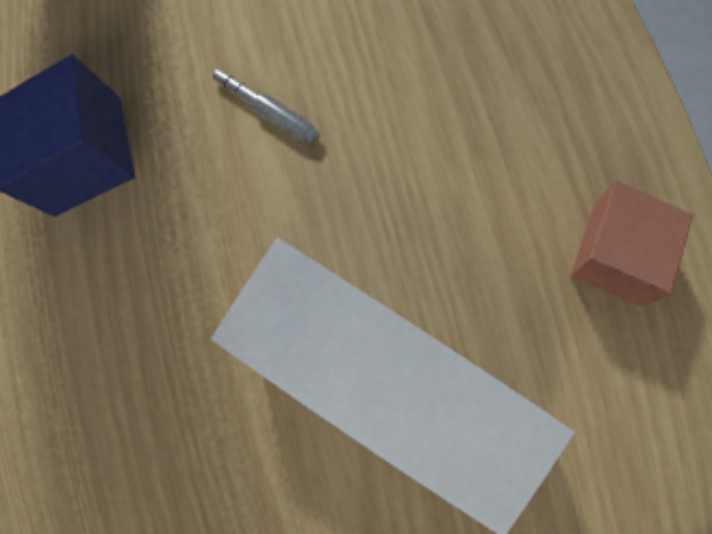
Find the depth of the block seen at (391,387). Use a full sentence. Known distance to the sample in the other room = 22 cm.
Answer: Measured from the camera, the block seen at (391,387) is 18.2 cm away.
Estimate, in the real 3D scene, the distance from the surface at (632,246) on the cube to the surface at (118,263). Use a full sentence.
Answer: The segment joining the surface at (632,246) on the cube and the surface at (118,263) has a length of 21.8 cm.
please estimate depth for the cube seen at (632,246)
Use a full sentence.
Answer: The depth at the cube seen at (632,246) is 20 cm.
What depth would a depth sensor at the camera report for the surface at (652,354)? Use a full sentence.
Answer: The range from the camera to the surface at (652,354) is 22.2 cm.
